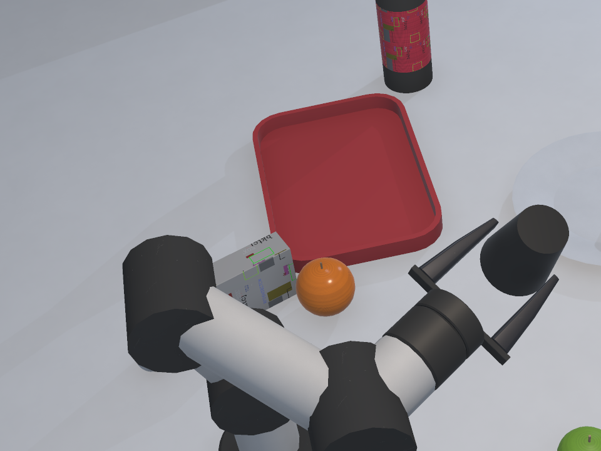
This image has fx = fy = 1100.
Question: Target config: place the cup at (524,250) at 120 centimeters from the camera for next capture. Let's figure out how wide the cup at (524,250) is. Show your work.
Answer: Distance from the camera ~ 107.8 cm
Edges: (503, 226), (550, 273)
Size in the image = sqrt((550 - 503)**2 + (273 - 226)**2) = 66 px
Real size = distance from the camera * size in the image / focal length = 107.8 * 66 / 1100 = 6.5 cm
